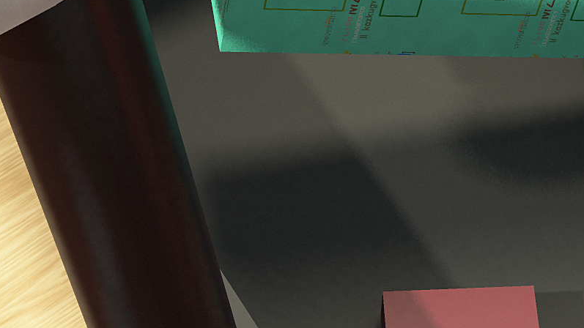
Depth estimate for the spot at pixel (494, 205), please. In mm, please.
1005 millimetres
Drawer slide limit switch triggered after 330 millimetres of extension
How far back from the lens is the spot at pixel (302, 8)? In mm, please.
895 millimetres
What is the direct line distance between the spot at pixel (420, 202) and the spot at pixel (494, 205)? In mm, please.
41 millimetres
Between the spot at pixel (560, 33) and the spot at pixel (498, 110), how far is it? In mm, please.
112 millimetres
